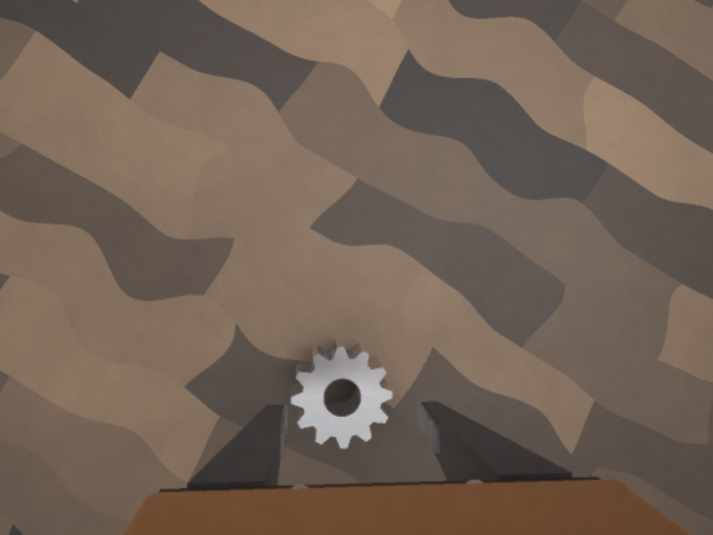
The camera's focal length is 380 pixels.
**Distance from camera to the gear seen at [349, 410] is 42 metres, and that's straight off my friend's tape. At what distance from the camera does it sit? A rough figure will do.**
I think there's been a mix-up: it looks like 0.15 metres, not 42 metres.

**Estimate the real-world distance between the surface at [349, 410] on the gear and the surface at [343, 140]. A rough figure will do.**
0.1 metres

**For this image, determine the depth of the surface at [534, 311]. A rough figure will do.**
0.17 metres

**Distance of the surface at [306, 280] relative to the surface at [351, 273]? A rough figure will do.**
0.02 metres

